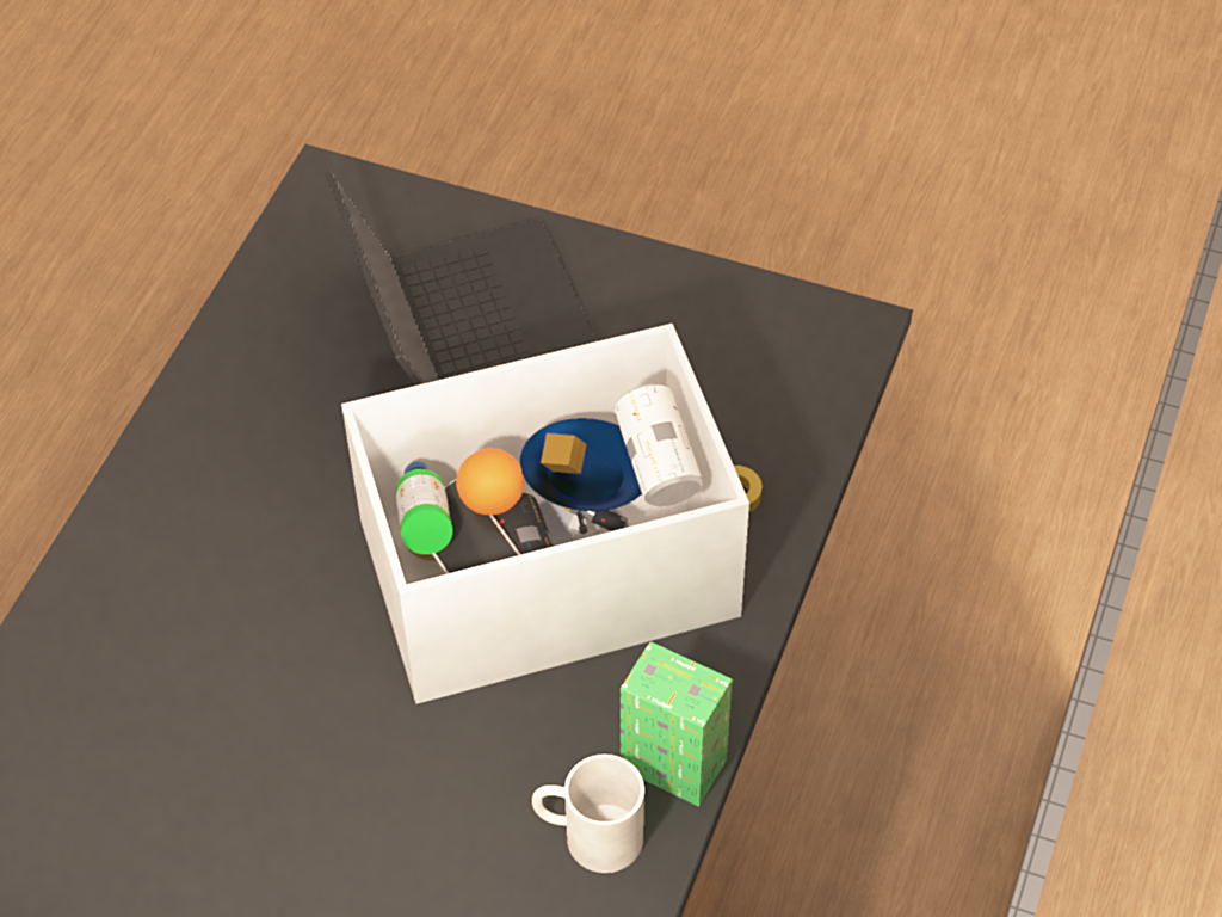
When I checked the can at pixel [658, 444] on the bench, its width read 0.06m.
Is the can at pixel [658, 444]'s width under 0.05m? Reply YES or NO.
NO
